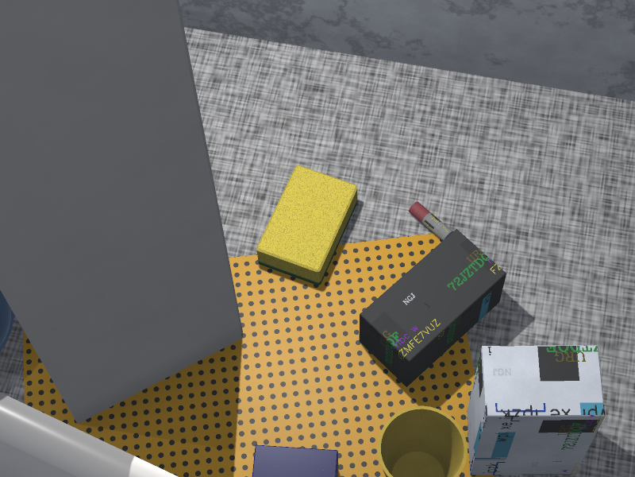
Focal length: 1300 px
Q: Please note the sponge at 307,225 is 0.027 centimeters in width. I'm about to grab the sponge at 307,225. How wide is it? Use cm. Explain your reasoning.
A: 0.027 centimeters can't be right, so I'll go by the picture.
Distance from the camera: about 131.5 cm
Opposite edges: (275, 210), (340, 239)
Apparent size = sqrt((340 - 275)^2 + (239 - 210)^2) = 71 px
Real size = distance from the camera * apparent size / focal length = 131.5 * 71 / 1300 = 7.2 cm
